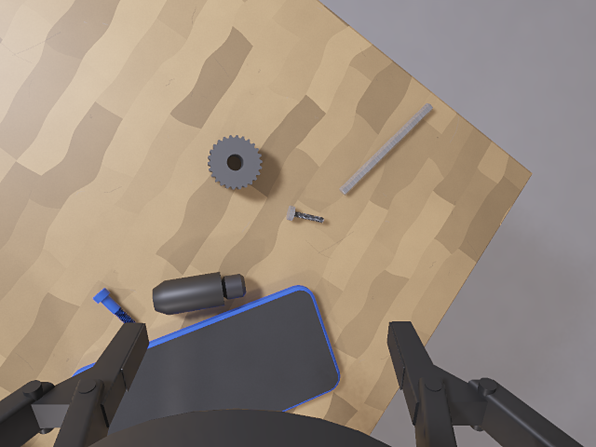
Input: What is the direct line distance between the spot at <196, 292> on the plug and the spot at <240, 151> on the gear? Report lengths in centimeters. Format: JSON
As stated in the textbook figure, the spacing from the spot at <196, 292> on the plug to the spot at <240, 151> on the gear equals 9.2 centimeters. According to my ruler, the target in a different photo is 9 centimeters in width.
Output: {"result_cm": 9.2}
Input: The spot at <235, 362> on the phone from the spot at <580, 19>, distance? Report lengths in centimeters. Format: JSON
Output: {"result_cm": 167.3}
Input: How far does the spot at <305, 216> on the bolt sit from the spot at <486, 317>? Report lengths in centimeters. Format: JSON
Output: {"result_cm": 133.4}
